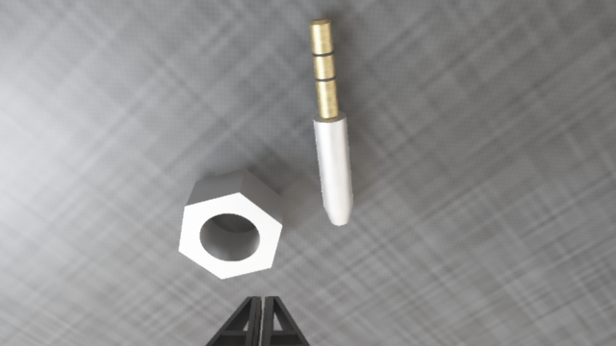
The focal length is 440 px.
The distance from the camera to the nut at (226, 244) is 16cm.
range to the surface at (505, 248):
17.3cm.
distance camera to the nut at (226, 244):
16cm.
